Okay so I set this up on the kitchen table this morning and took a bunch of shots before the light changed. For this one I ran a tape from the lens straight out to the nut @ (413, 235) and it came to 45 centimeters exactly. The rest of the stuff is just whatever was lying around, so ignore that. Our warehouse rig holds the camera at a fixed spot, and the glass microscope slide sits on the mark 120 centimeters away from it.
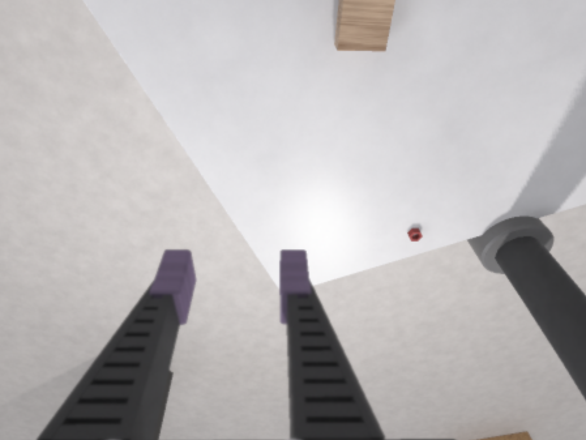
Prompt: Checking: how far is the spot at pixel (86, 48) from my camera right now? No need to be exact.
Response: ~92 centimeters

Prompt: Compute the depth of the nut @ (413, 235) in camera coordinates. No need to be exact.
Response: 45 centimeters

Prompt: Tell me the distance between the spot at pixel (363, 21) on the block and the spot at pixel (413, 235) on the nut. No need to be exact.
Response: ~26 centimeters

